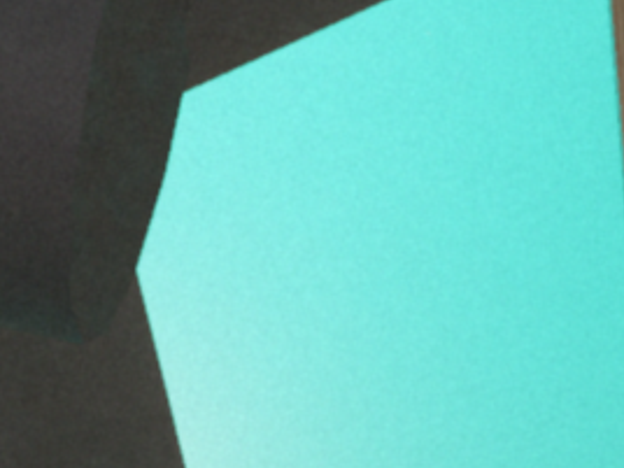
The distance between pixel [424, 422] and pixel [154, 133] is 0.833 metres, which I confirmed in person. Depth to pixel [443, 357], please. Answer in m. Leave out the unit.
1.492

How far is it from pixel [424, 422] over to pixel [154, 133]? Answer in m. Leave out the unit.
0.833

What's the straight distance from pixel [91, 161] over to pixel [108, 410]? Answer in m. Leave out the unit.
0.217

